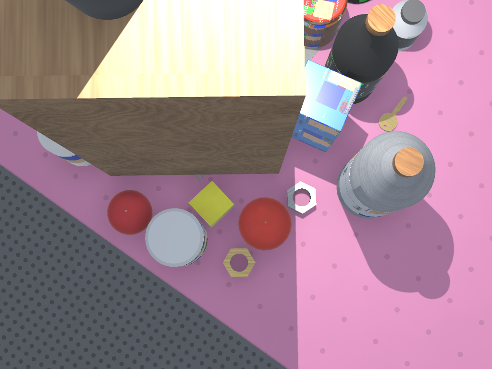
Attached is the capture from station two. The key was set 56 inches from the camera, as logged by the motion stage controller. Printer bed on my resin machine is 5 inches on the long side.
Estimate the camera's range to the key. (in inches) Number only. 56
